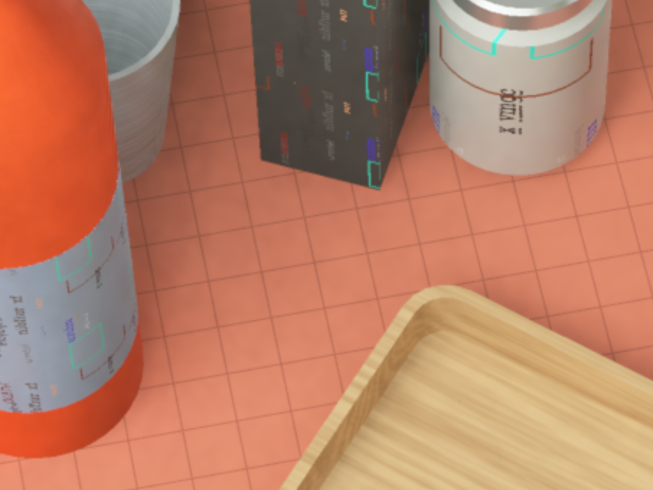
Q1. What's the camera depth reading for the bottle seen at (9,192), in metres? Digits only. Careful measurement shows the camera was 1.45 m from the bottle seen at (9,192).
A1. 1.45

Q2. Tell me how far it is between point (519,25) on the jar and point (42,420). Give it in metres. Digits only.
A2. 0.25

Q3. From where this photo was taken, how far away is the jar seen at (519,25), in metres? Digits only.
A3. 1.59

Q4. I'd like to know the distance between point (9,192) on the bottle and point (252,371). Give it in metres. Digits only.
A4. 0.22

